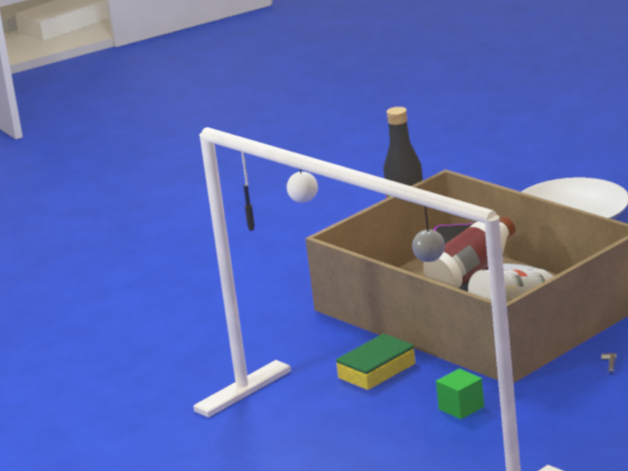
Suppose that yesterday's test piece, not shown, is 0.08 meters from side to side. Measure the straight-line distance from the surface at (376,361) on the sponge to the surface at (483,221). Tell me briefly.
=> The surface at (376,361) on the sponge and the surface at (483,221) are 0.53 meters apart.
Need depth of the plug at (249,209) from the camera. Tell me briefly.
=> Relative to the camera, the plug at (249,209) sits at a depth of 2.98 meters.
